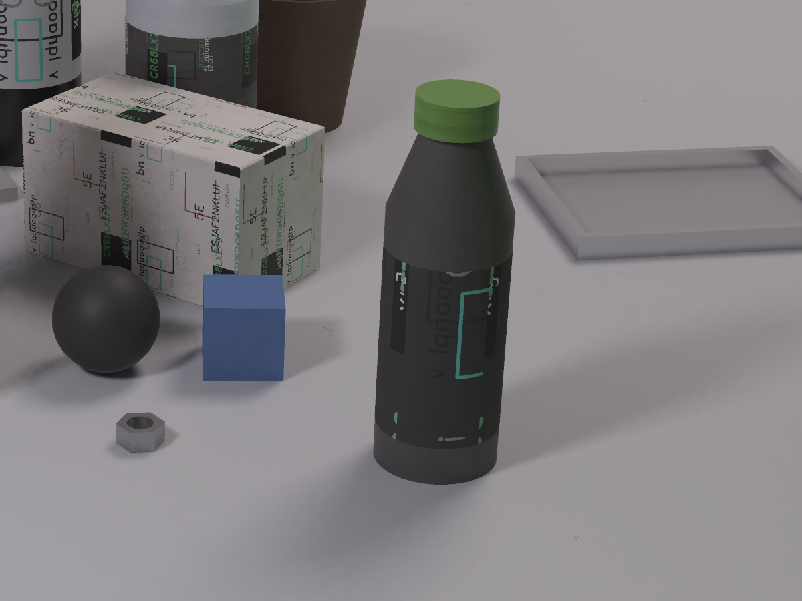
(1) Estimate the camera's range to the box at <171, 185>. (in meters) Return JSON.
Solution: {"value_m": 0.95}
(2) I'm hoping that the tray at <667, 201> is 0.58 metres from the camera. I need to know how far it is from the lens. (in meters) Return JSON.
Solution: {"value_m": 1.1}
